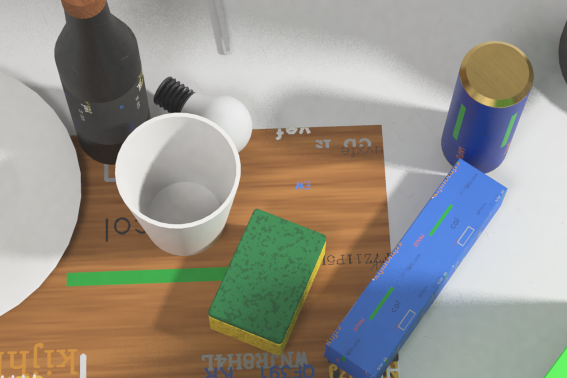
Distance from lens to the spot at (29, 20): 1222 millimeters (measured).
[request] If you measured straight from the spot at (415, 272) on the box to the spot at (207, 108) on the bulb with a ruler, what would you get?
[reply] 204 millimeters
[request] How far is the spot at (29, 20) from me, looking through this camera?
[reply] 1222 millimeters
